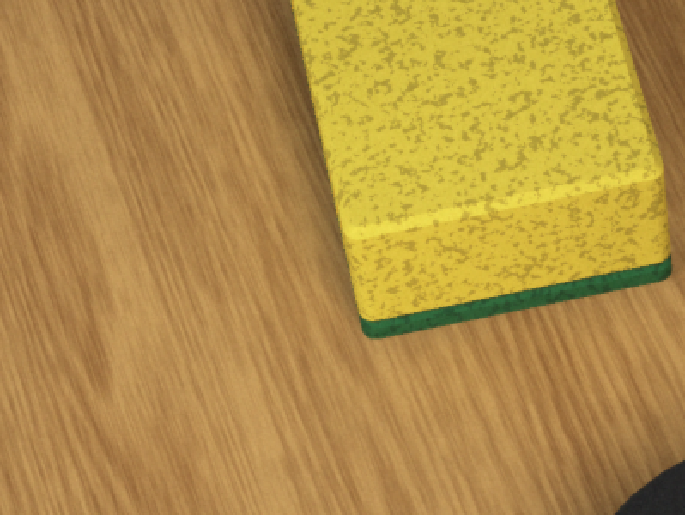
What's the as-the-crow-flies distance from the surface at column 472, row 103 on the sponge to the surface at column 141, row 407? 0.104 meters
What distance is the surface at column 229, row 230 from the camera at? 0.905 meters
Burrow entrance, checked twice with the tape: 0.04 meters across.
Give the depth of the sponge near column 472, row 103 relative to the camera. 0.868 meters
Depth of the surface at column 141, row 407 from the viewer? 0.873 meters
